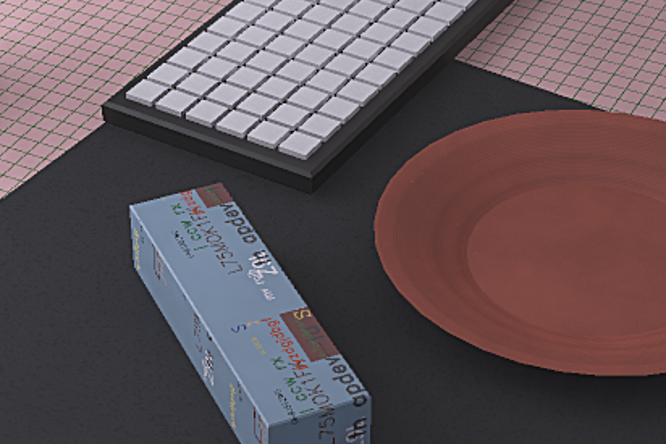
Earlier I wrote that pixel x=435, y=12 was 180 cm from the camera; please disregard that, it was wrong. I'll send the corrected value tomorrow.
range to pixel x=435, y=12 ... 111.2 cm
